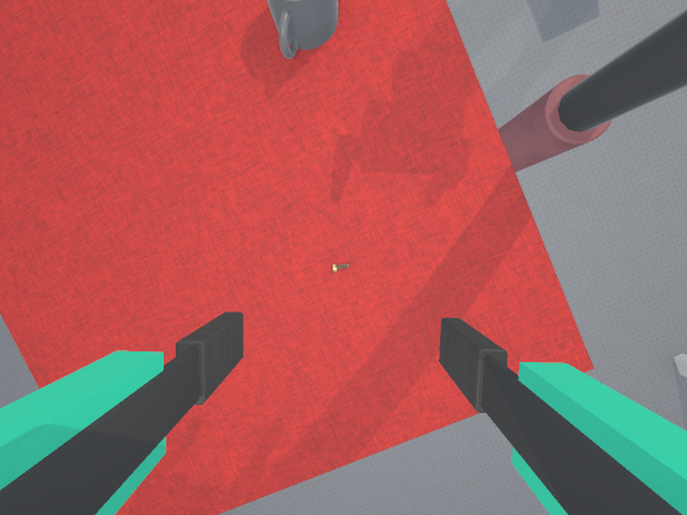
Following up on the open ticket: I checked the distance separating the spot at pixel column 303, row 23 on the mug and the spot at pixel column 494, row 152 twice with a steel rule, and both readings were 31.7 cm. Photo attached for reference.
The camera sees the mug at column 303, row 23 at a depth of 34.4 cm.
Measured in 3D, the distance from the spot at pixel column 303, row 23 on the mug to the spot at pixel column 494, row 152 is 31.7 cm.
